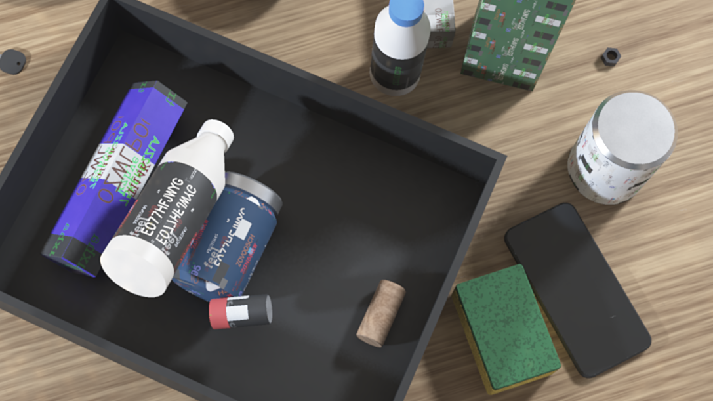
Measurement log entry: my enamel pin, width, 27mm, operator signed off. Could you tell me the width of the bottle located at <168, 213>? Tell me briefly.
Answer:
For the bottle located at <168, 213>, the width is 58mm.
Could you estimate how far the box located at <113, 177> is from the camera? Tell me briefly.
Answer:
The distance from the camera to the box located at <113, 177> is 1040mm.
